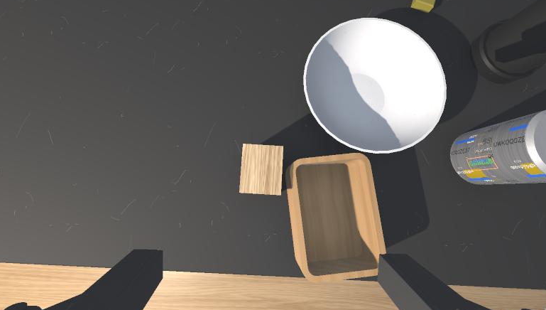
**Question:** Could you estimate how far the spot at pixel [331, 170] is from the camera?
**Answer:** Approximately 13.9 inches.

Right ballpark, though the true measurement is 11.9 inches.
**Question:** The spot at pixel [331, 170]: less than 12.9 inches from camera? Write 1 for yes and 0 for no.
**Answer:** 1

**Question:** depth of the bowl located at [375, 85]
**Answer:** Approximately 12.6 inches.

